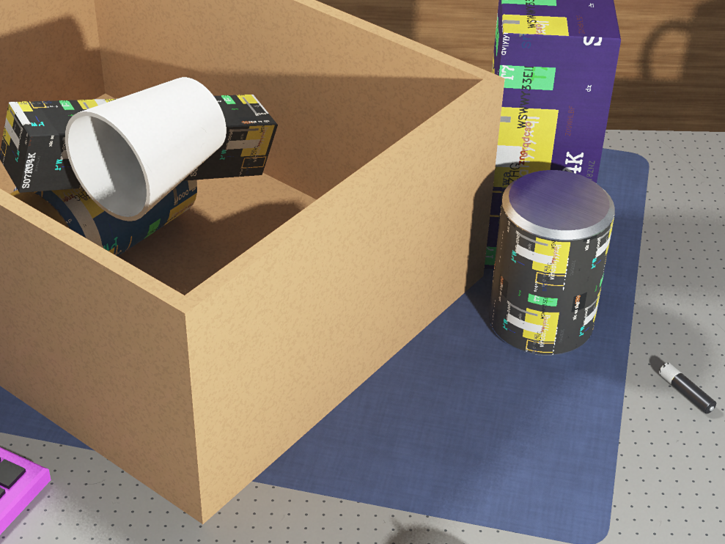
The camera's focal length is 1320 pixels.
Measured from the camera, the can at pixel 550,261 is 85.4 cm away.
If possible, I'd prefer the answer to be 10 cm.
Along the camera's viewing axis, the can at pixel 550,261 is 85.4 cm out.
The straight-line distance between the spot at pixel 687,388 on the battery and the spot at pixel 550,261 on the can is 12.9 cm.
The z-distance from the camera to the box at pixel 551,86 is 87.9 cm.
